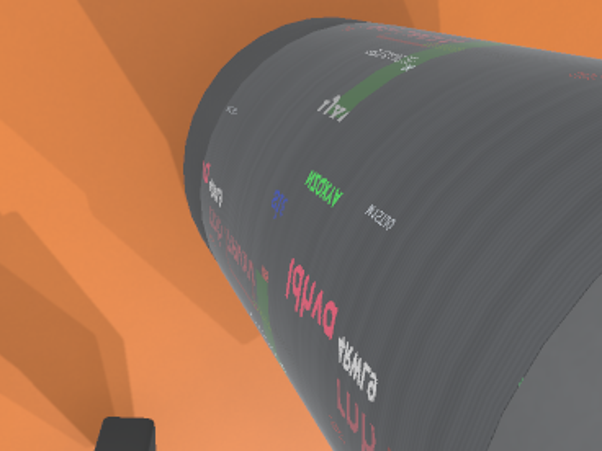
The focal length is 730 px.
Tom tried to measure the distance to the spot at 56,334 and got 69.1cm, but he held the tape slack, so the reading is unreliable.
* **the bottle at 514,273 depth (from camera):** 4.6cm
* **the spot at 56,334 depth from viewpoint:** 12.9cm
